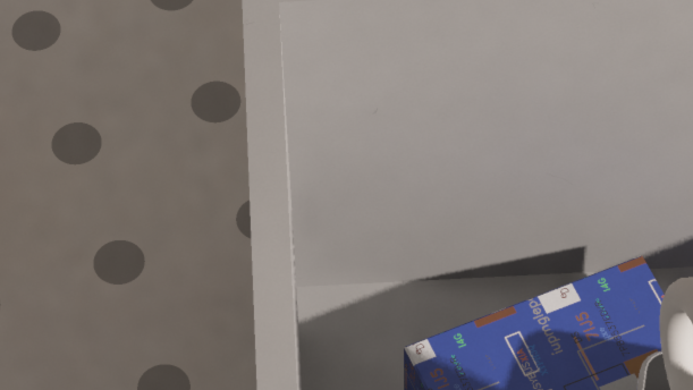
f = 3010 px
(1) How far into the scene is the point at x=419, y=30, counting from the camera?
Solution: About 90 cm
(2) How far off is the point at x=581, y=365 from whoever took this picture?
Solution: About 96.9 cm
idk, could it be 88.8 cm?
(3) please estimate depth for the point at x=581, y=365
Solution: About 96.9 cm
